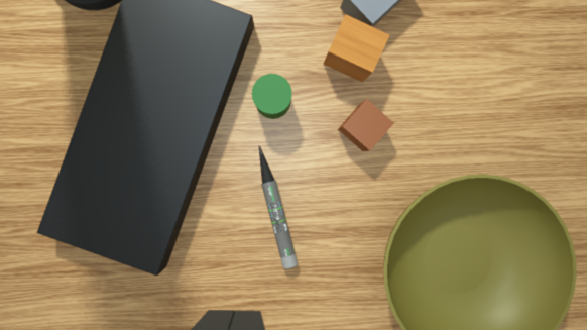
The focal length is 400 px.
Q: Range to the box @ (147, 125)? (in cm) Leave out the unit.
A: 36.4
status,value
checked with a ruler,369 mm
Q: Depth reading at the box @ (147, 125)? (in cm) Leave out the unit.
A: 36.9
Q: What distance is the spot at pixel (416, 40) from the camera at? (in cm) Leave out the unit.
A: 40.8
